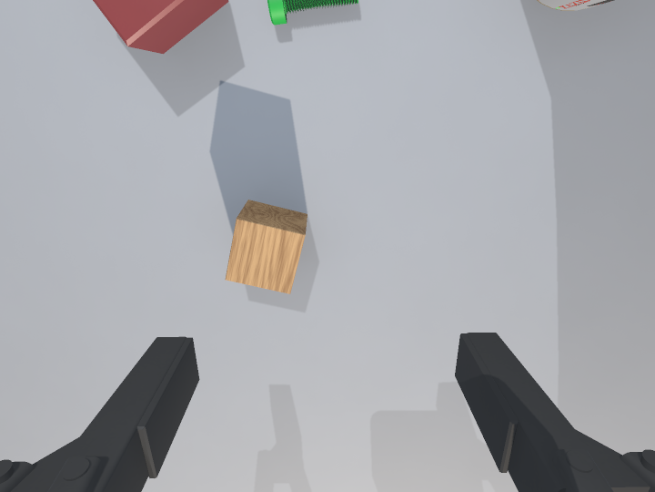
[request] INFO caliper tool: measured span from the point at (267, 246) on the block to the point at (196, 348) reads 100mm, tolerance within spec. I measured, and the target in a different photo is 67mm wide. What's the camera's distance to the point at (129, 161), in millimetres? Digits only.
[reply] 193
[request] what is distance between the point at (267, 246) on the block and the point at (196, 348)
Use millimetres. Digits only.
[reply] 100
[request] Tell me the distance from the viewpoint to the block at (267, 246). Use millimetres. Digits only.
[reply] 178
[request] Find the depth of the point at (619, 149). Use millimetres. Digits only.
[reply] 195
